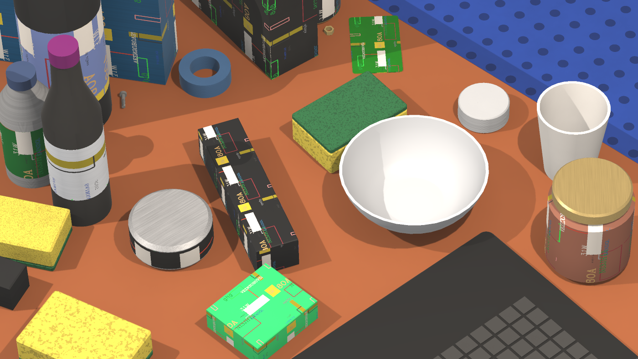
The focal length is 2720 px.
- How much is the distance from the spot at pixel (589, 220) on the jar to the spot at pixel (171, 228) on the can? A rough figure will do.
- 0.4 m
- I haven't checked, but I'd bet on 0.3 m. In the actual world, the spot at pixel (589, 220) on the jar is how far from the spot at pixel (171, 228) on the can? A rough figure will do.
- 0.4 m
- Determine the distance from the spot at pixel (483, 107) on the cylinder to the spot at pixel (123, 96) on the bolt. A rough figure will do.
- 0.4 m
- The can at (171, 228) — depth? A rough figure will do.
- 2.7 m
